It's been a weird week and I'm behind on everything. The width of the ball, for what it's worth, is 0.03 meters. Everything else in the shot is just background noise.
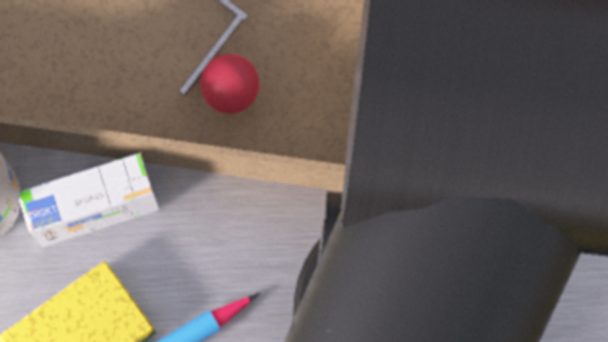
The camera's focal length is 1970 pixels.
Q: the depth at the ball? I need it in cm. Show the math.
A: True span = 3.0 cm, as given
Endpoints: (200, 83), (258, 83)
Span in pixels = 258 - 200 = 58 px
Depth = focal length * true span / span in pixels = 1970 * 3.0 / 58 = 101.9 cm
